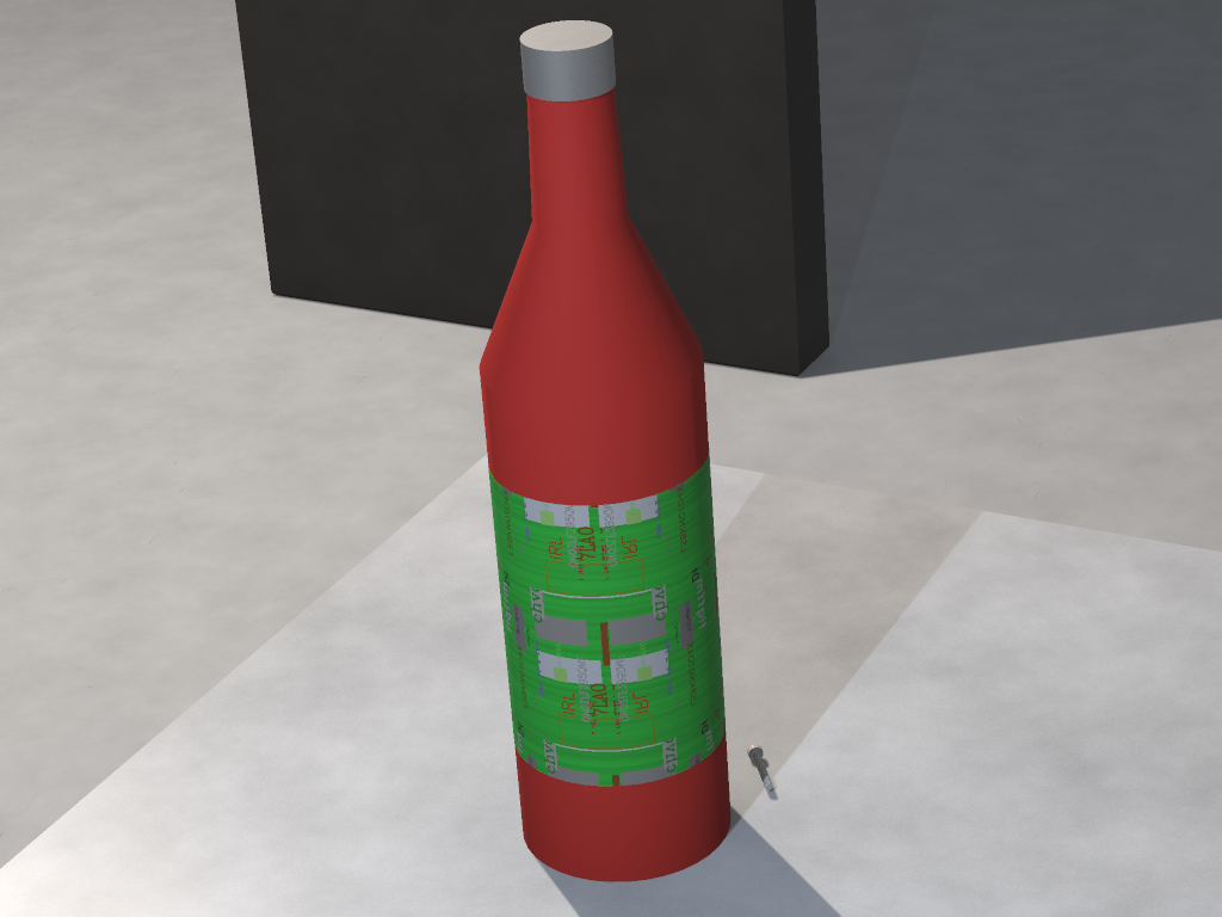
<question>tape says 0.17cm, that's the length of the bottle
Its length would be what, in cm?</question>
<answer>That 0.17cm doesn't fit this picture. I'd estimate 30.6cm.</answer>
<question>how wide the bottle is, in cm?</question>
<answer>7.4cm.</answer>
